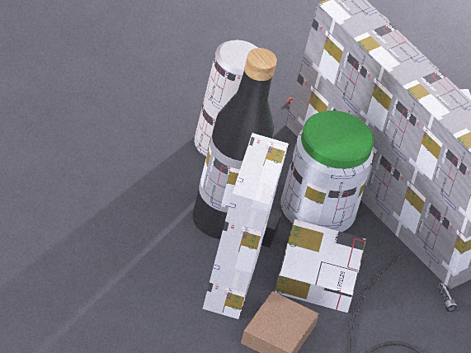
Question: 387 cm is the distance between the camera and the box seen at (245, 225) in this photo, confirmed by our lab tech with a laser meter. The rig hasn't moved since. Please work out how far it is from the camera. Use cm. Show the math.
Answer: Distance from the camera = 387.0 cm (from the question)
Answer: 387.0 cm
